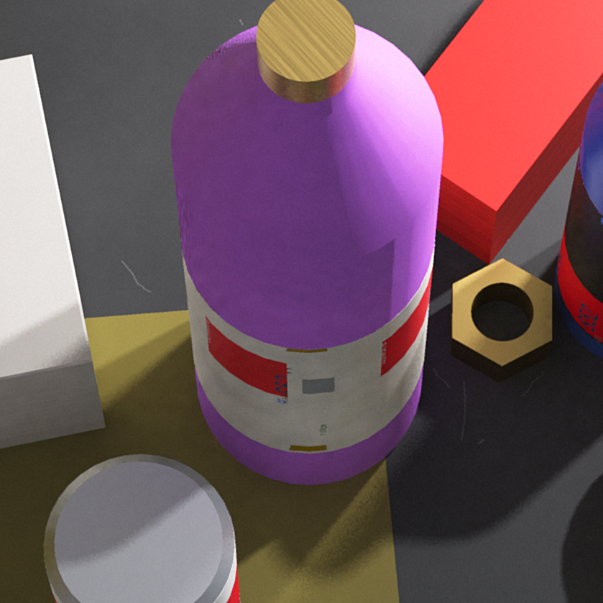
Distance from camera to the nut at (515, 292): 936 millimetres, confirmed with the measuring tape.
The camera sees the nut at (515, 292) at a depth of 936 millimetres.
